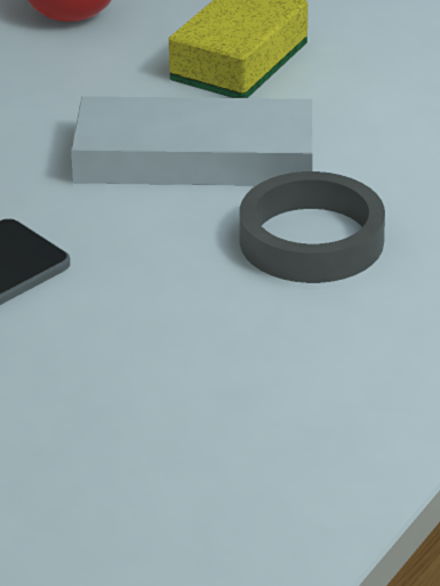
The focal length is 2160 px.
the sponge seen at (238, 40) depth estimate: 160 cm
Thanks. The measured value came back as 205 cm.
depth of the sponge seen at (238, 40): 205 cm
